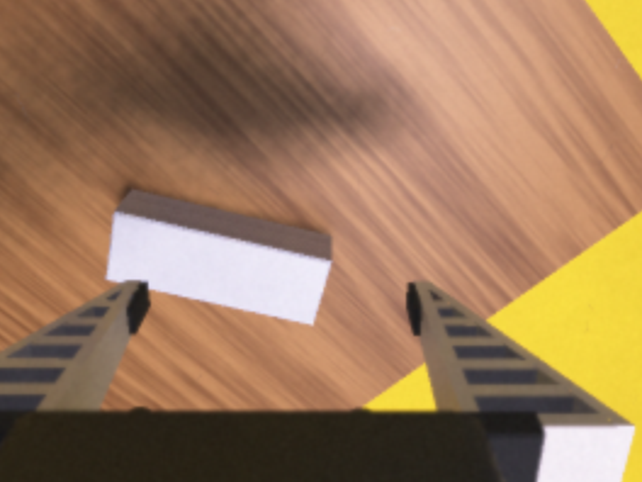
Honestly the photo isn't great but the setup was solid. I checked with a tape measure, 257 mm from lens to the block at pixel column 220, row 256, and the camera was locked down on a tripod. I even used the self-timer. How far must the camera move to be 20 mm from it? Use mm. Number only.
237
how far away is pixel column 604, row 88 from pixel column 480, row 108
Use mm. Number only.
52
